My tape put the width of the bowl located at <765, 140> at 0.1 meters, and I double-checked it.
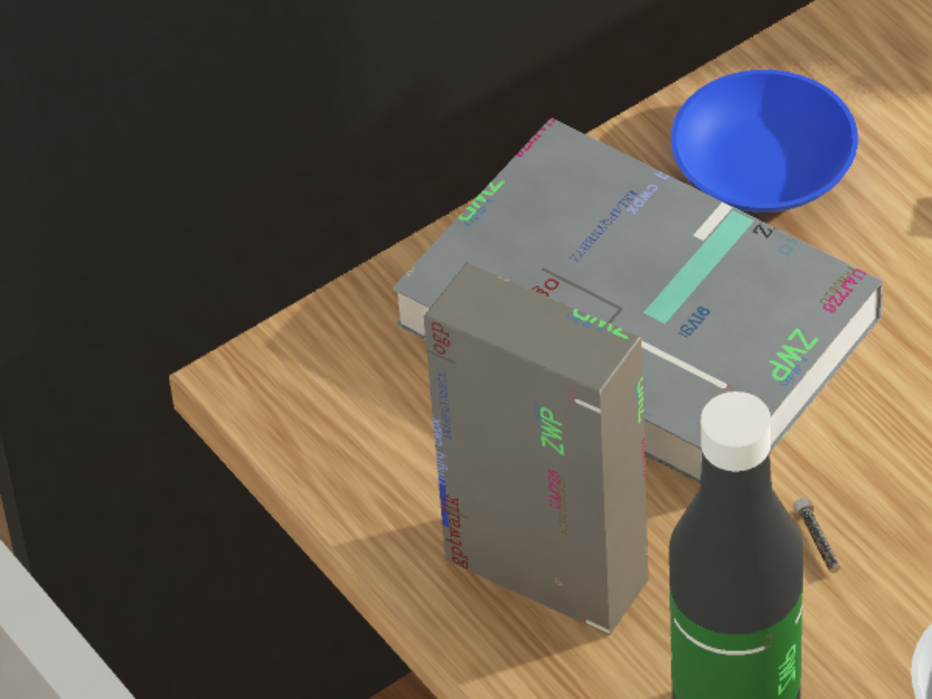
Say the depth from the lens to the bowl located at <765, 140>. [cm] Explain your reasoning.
Actual span = 10.0 cm, as given
Edges: (671, 141), (856, 141)
Span in the image = 856 − 671 = 185 px
Focal length ≈ 4060 px
Depth = focal length × actual span ÷ span in the image = 4060 × 10.0 ÷ 185 = 219.5 cm
